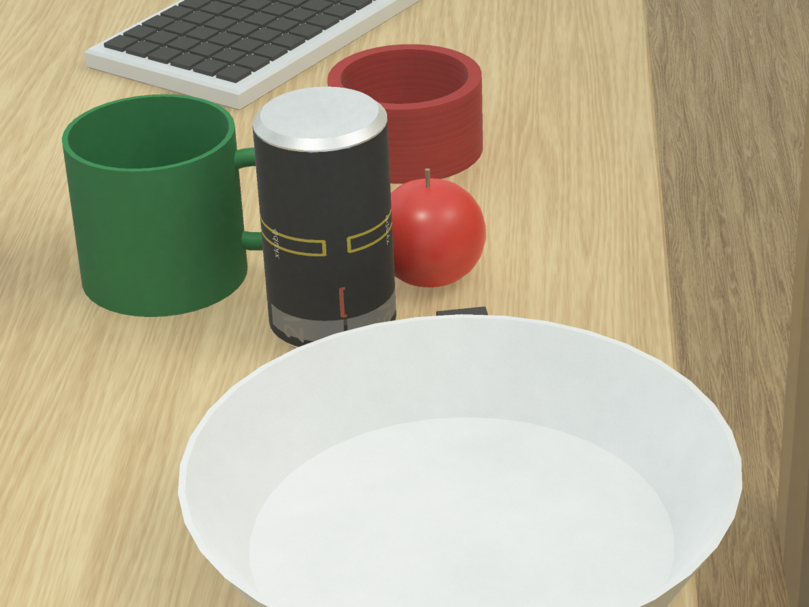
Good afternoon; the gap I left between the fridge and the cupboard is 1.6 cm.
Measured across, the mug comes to 8.8 cm.
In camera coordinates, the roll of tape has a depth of 115.7 cm.
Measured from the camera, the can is 97.3 cm away.
